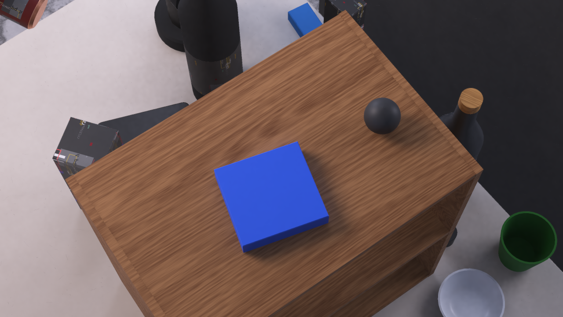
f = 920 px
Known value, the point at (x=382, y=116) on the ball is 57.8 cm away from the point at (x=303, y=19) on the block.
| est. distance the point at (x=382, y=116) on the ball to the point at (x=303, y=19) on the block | 57.8 cm |
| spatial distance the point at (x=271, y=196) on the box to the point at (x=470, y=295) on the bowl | 51.2 cm |
